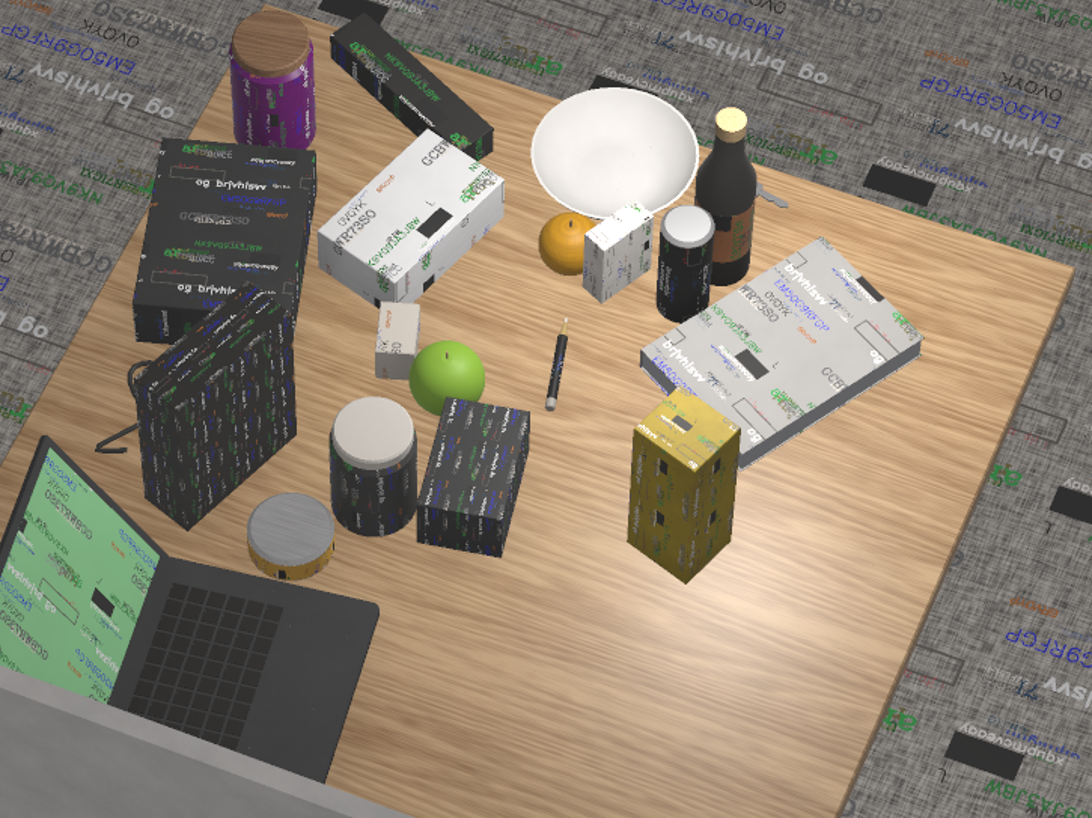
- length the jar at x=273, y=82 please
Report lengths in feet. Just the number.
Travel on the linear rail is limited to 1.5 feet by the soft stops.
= 0.5
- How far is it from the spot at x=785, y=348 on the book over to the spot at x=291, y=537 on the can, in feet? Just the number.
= 1.8
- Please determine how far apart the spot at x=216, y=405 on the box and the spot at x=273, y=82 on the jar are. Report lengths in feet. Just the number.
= 1.4
